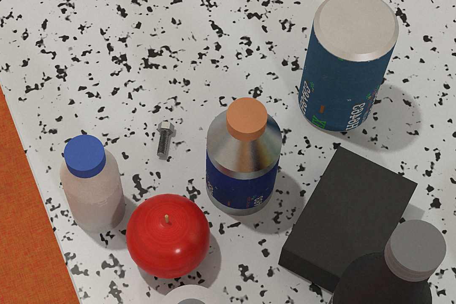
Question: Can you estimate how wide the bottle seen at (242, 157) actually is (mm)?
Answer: 55 millimetres or so.

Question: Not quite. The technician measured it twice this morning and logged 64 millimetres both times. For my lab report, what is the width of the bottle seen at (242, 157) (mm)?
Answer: You said it's 64 millimetres.

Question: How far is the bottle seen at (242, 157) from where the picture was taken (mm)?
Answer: That's 746 millimetres.

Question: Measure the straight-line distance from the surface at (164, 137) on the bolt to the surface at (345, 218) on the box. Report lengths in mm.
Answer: I get 202 millimetres.

